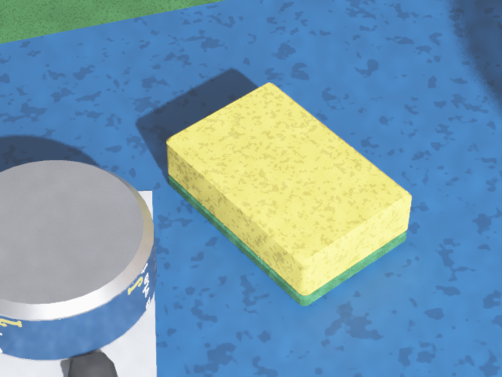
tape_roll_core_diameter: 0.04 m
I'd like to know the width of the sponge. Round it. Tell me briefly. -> The sponge: about 0.07 m.
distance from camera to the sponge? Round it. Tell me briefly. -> About 0.58 m.
